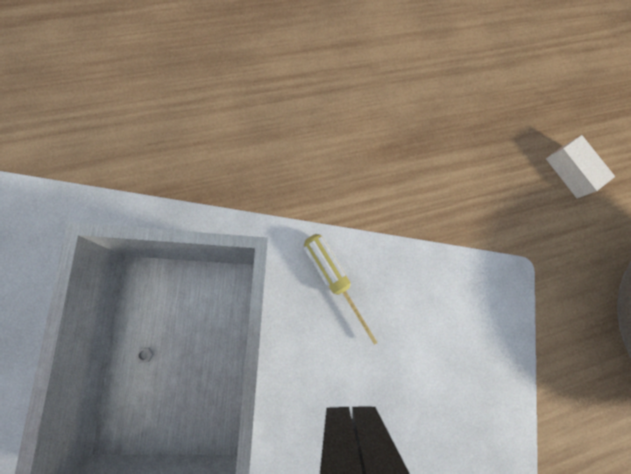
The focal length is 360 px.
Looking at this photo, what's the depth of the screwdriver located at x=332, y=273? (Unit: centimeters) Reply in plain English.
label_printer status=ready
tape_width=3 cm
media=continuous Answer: The screwdriver located at x=332, y=273 has a depth from the camera of 27.3 cm.
